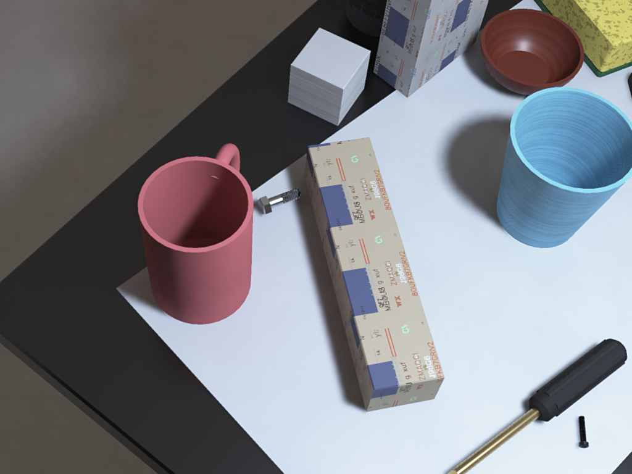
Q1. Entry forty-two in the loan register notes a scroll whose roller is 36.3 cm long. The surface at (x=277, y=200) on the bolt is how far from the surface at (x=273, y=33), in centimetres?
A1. 121.1 cm.

